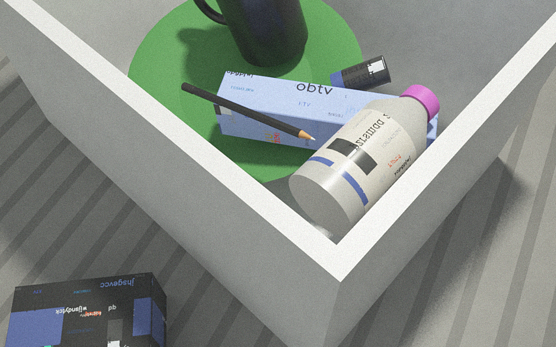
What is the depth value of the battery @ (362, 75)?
Estimated at 446 millimeters.
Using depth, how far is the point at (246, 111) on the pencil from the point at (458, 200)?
I get 228 millimeters.
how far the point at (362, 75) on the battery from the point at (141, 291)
262 millimeters
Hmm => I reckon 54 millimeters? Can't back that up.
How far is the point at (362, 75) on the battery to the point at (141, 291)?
Roughly 262 millimeters in a straight line.
